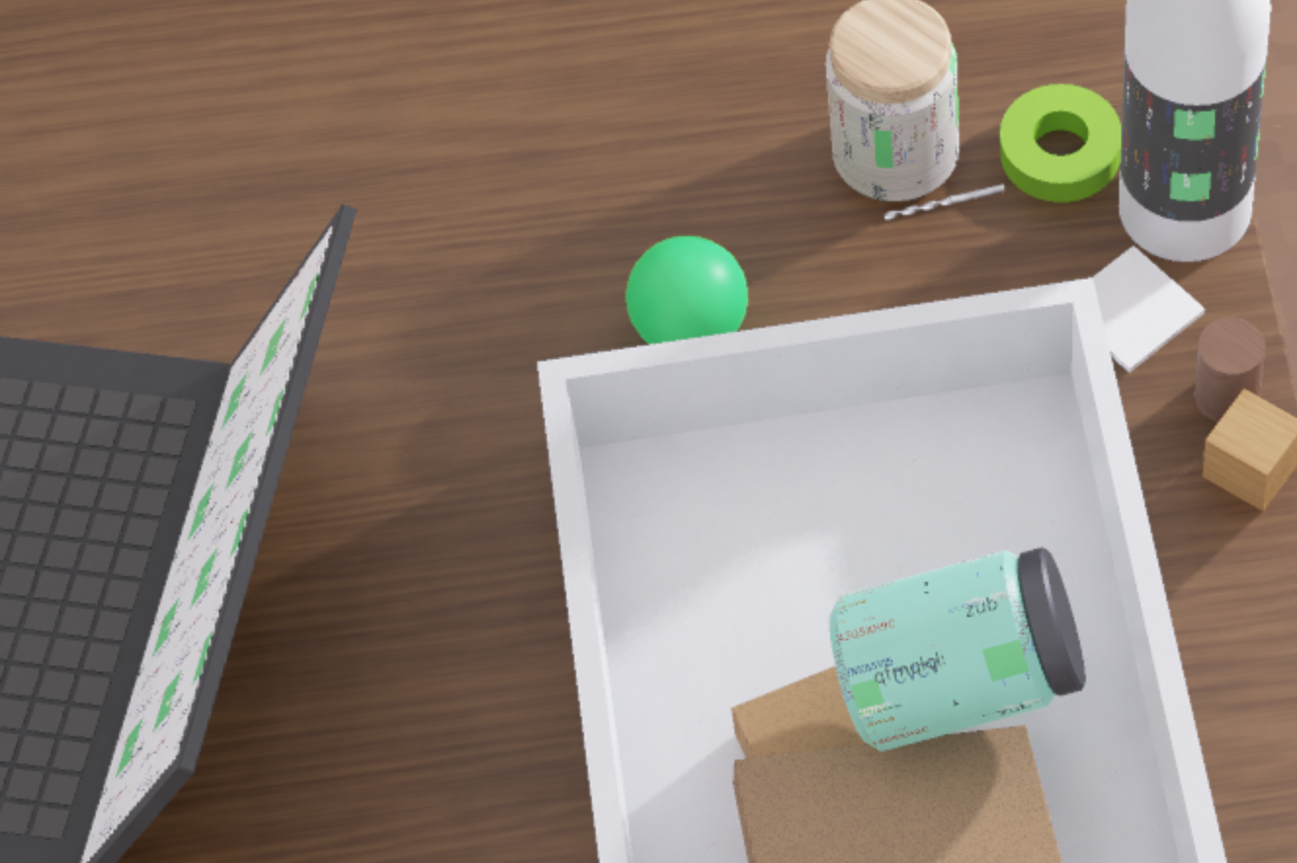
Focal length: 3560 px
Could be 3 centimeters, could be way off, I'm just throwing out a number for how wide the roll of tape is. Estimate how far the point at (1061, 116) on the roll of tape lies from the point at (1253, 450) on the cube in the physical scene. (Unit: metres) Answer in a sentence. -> The segment joining the point at (1253, 450) on the cube and the point at (1061, 116) on the roll of tape has a length of 0.26 metres.
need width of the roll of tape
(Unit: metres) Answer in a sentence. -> The true width of the roll of tape is 0.07 metres.
